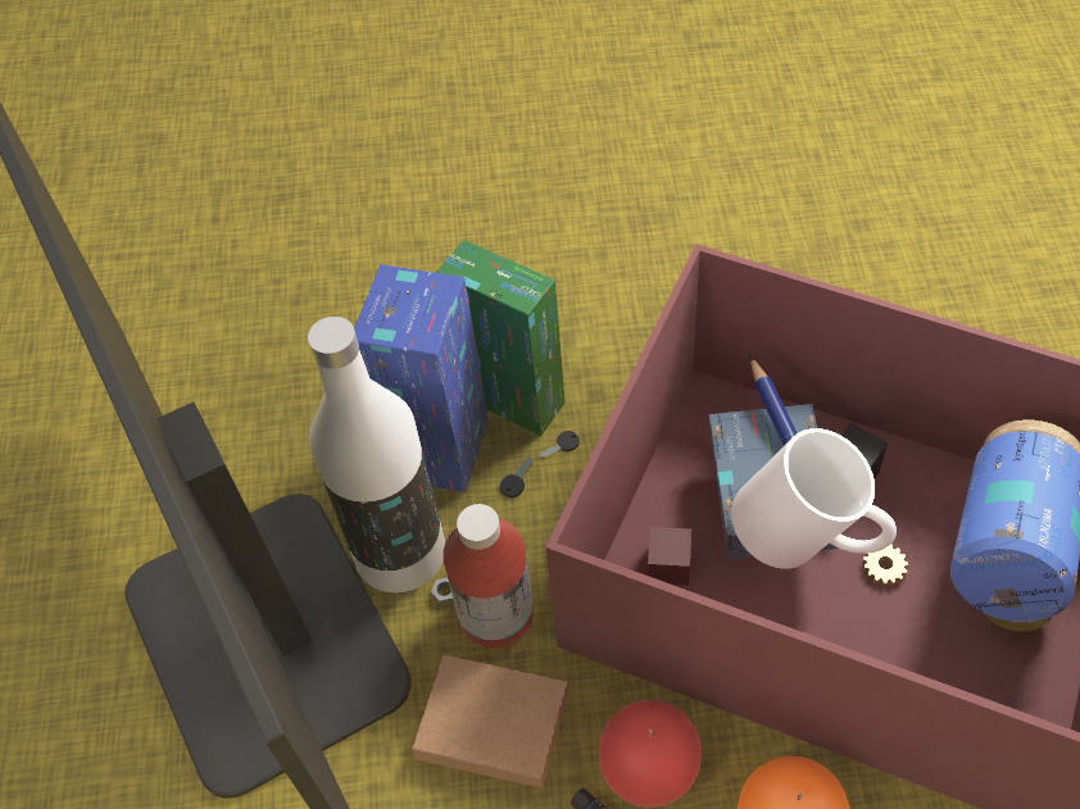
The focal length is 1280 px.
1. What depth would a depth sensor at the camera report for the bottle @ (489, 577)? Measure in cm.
93.8 cm
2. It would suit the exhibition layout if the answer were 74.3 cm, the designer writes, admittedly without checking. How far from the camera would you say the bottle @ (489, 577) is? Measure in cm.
93.8 cm
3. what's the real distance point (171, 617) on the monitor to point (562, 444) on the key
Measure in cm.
35.1 cm
